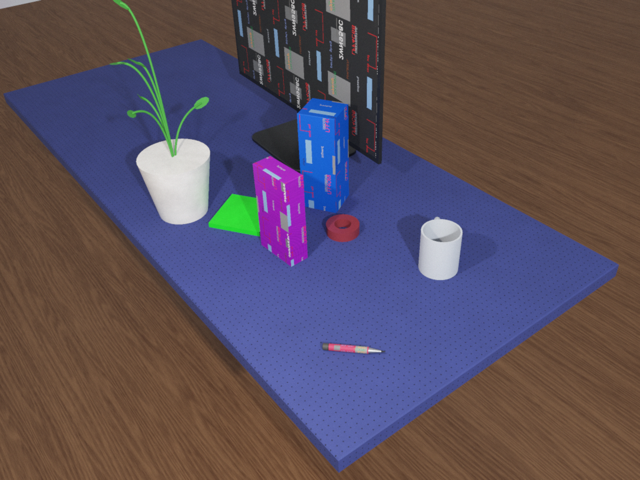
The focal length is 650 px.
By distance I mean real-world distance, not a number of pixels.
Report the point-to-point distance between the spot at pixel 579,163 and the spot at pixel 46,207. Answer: Straight line: 2266 mm.
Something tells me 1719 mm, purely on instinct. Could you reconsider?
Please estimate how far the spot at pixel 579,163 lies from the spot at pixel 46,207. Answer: Roughly 2266 mm.
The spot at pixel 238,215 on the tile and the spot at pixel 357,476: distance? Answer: Close to 782 mm.
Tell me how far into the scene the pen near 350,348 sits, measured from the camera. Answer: The depth is 981 mm.
